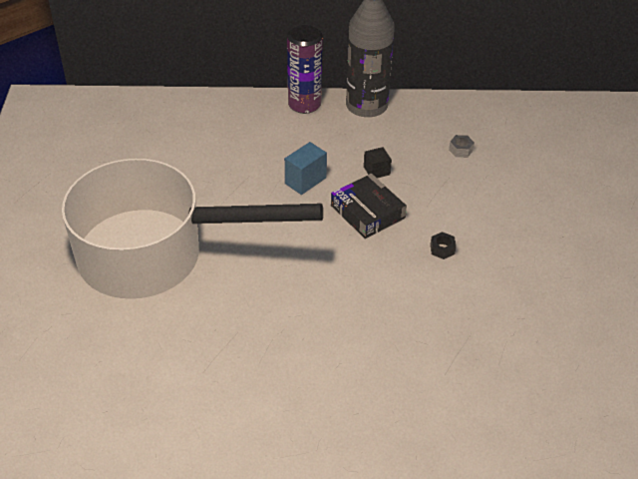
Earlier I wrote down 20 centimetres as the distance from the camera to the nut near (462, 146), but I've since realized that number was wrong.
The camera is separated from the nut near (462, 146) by 146.1 centimetres.
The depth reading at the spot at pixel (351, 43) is 143 centimetres.
